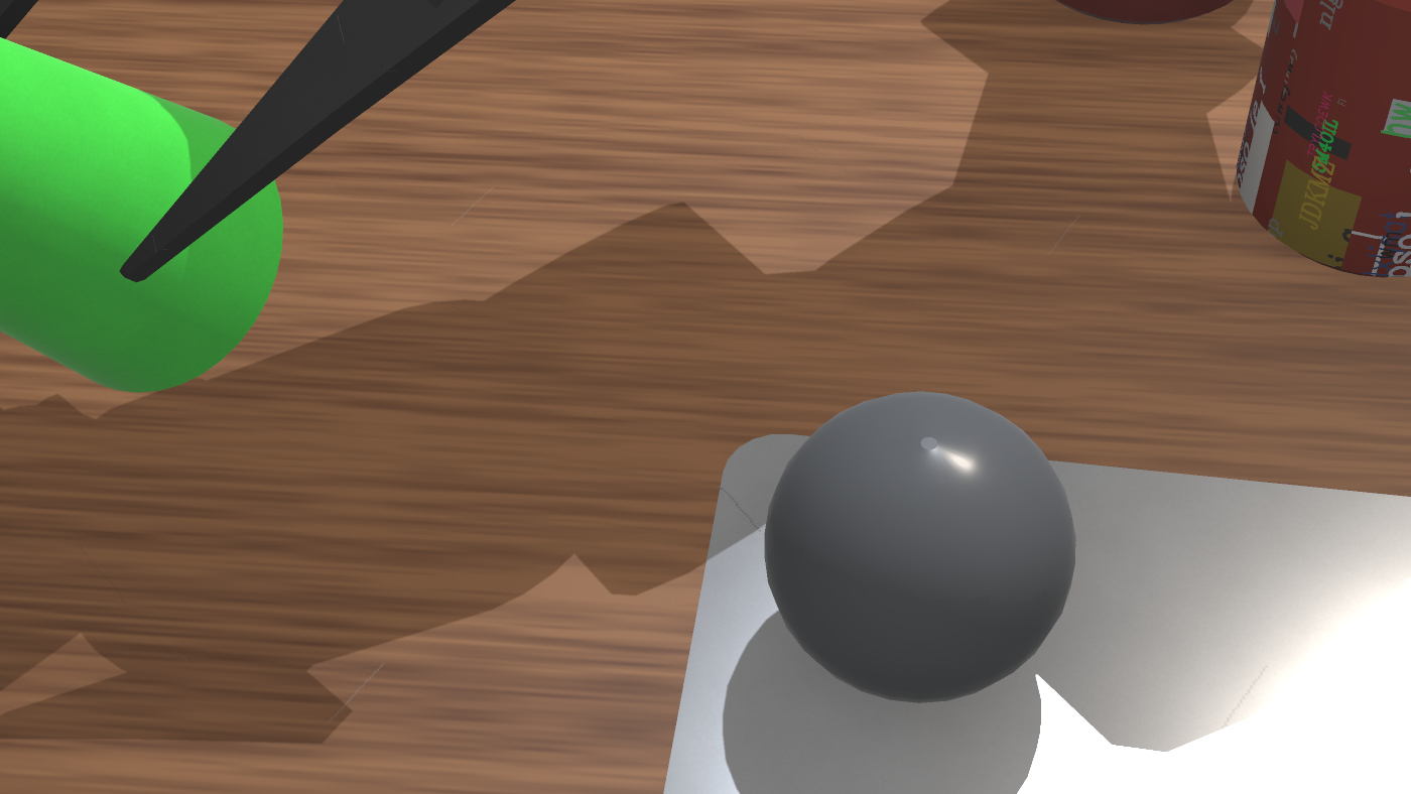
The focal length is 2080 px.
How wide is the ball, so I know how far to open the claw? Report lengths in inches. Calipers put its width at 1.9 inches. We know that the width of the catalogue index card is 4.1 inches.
1.9 inches.
